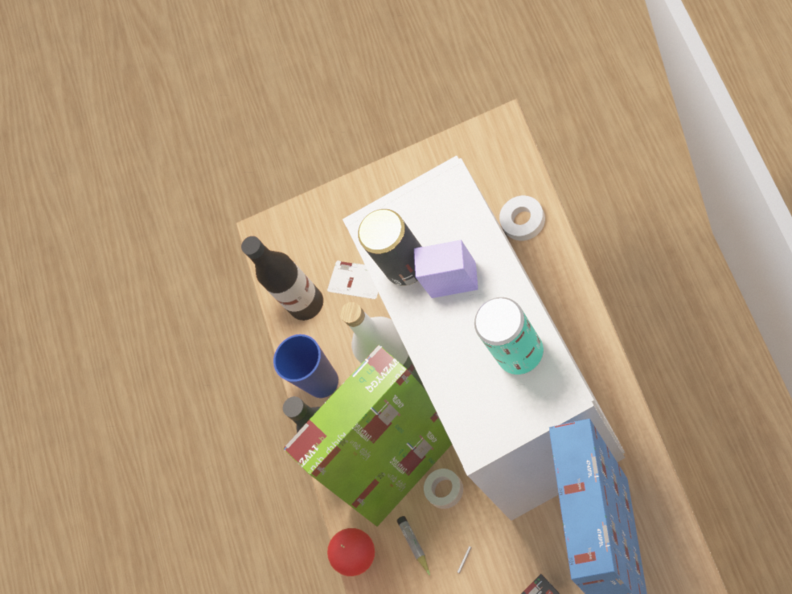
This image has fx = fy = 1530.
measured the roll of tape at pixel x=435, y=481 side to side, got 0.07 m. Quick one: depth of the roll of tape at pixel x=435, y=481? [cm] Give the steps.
Actual span = 7.0 cm (from the question)
Edge pixels: (429, 474), (457, 502)
Span in the image = sqrt((457 - 429)**2 + (502 - 474)**2) = 40 px
Distance from the camera = focal length * actual span / span in the image = 1530 * 7.0 / 40 = 267.8 cm
